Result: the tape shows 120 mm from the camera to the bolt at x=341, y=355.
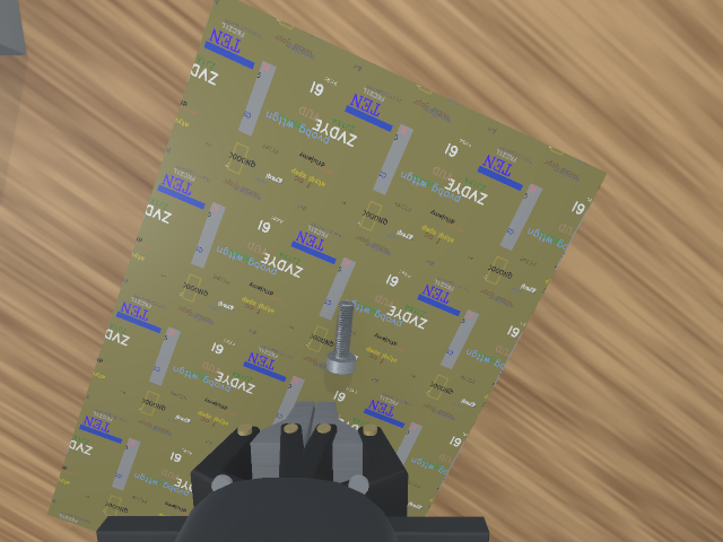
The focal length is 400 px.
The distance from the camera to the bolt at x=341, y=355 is 120 mm.
